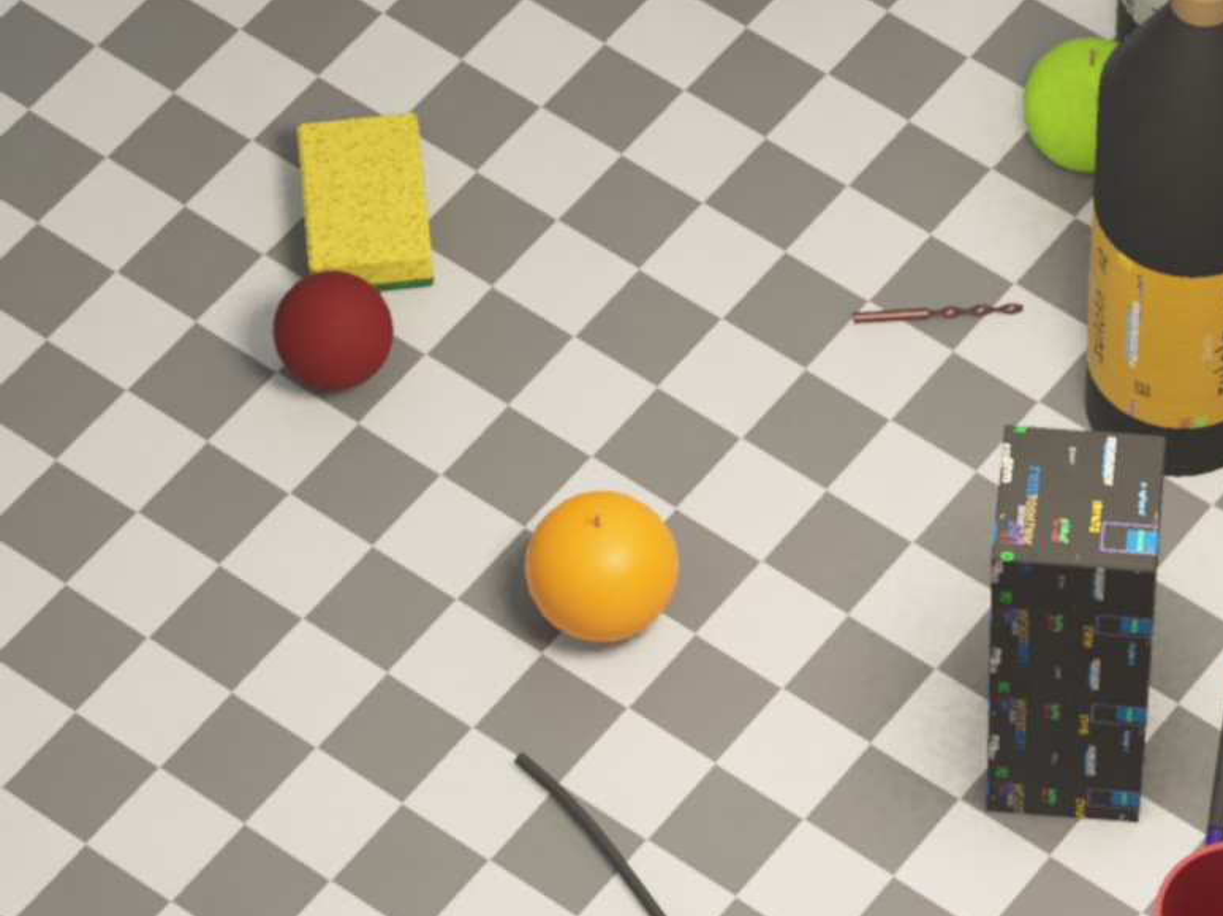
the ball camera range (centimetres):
252
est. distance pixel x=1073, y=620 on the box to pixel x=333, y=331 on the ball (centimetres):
43
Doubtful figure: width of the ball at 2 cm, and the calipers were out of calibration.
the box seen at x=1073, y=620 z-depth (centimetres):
230
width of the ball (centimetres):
6
